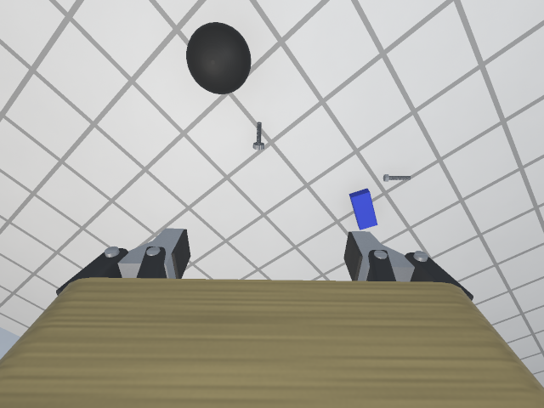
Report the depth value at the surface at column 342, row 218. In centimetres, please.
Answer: 27.3cm
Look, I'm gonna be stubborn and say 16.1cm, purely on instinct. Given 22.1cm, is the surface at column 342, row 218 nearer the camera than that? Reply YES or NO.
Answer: NO
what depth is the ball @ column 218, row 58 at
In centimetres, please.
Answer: 16.4cm
